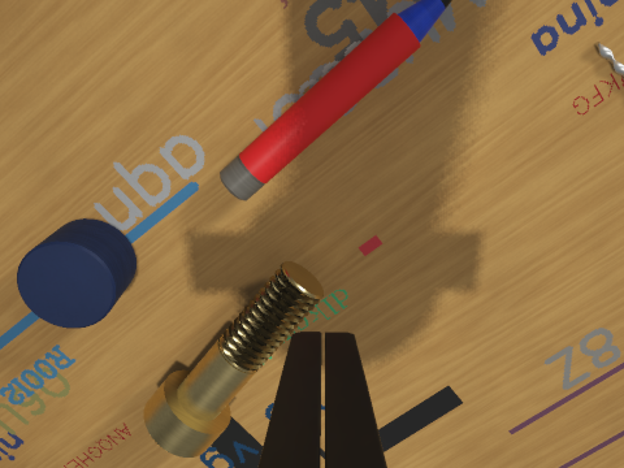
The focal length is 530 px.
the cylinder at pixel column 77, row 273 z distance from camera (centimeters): 18.2
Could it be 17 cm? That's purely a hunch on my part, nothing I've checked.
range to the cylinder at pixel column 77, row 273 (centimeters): 18.2
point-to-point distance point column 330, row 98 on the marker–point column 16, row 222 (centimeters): 12.8
